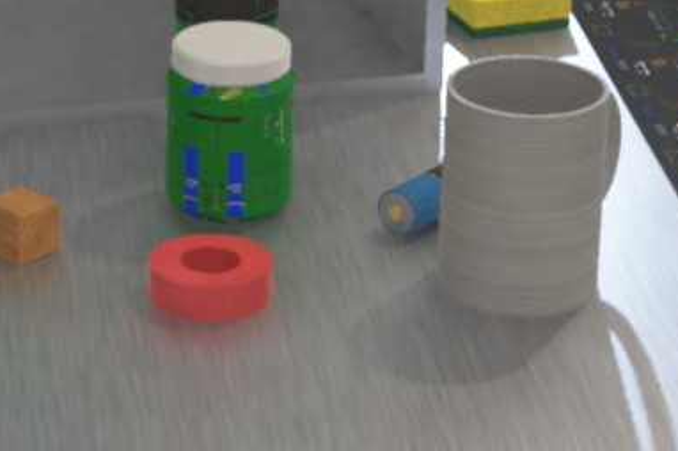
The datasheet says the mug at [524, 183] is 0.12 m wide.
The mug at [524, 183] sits 2.29 m from the camera.
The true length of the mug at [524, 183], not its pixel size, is 0.19 m.
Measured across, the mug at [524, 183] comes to 0.12 m.
